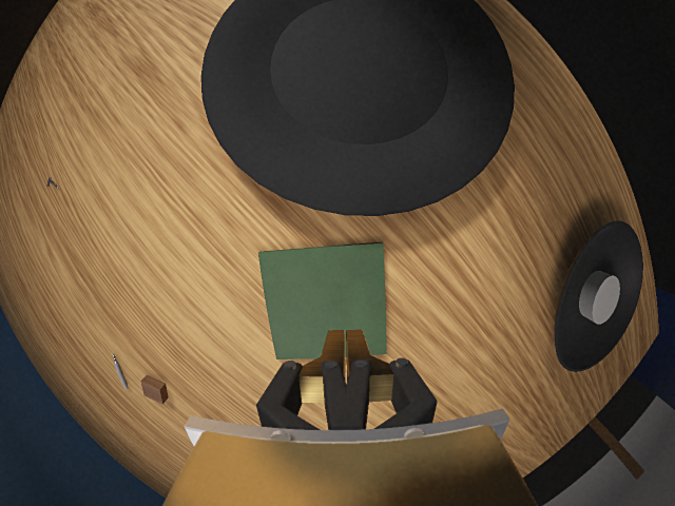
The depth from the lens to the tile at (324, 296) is 21.4 centimetres.
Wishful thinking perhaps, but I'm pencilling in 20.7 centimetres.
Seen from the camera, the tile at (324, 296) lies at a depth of 21.4 centimetres.
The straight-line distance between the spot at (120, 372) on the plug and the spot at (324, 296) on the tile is 29.1 centimetres.
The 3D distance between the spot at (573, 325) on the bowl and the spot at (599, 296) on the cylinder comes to 4.7 centimetres.
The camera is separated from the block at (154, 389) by 23.5 centimetres.
